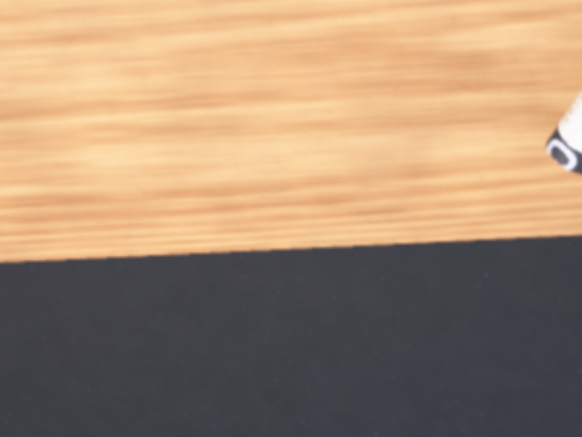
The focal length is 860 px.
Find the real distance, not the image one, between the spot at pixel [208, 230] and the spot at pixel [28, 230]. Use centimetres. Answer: 9.6 centimetres
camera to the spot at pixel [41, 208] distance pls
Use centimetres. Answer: 47.7 centimetres
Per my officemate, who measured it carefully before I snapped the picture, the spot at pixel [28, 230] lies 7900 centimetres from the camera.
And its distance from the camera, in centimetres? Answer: About 48.8 centimetres, going by the photo. Is 7900 centimetres a typo?
